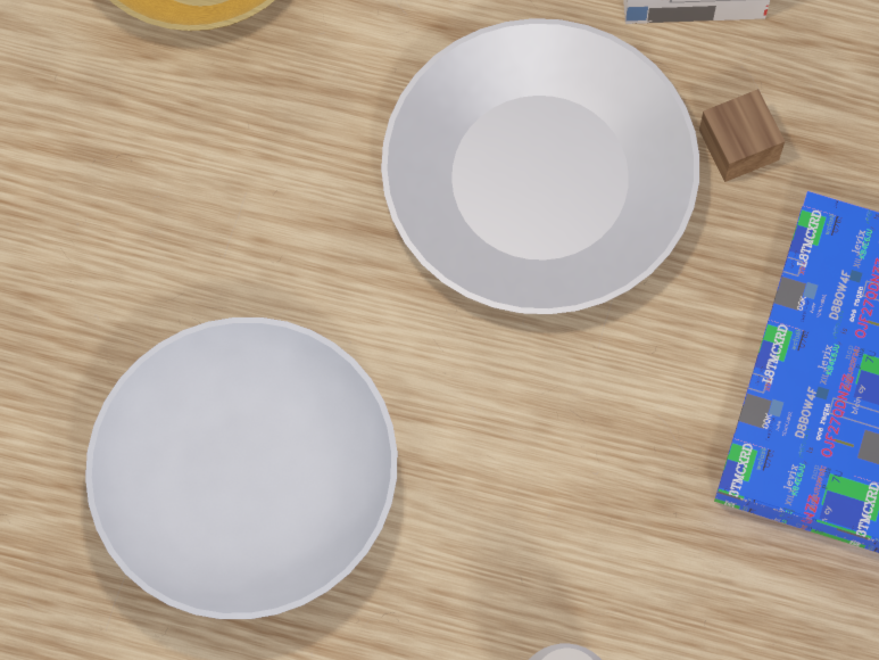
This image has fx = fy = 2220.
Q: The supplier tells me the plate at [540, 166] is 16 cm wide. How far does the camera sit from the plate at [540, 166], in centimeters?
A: 114.4
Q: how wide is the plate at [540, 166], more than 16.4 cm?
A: no
